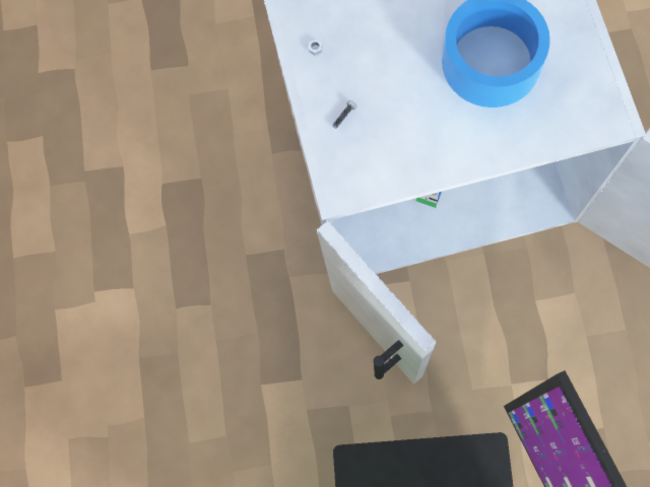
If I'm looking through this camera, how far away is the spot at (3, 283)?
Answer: About 1.163 metres
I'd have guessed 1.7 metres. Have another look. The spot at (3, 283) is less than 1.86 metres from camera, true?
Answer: Yes
